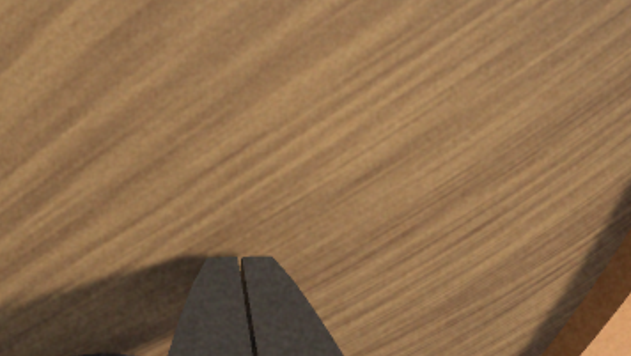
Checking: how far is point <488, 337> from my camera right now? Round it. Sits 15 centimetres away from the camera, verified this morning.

15 centimetres

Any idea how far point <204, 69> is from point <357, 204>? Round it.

about 4 centimetres

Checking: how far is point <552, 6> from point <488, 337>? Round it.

about 10 centimetres

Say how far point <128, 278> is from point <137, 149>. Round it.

about 3 centimetres

